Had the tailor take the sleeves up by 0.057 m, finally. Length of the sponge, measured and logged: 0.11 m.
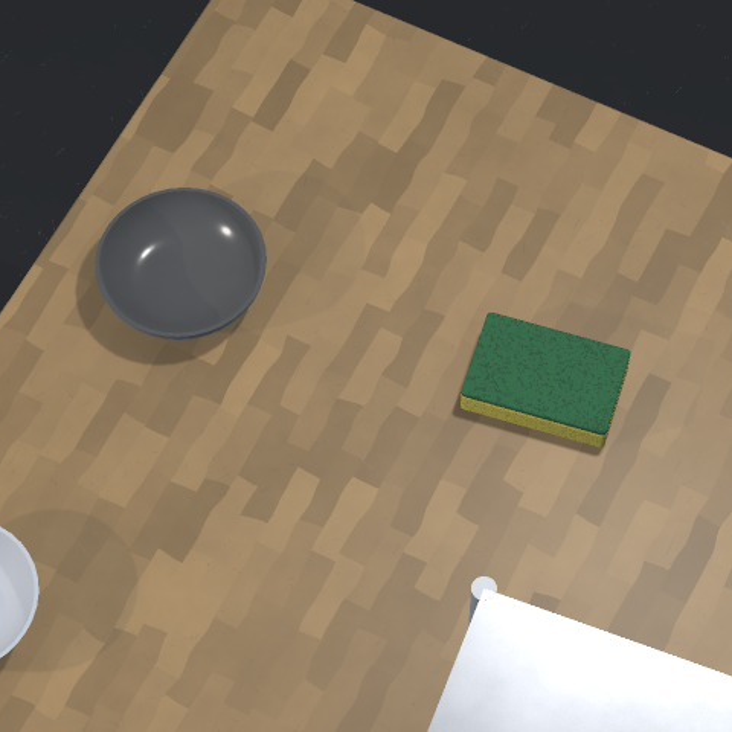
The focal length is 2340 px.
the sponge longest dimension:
0.11 m
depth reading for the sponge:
1.69 m
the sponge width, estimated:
0.07 m
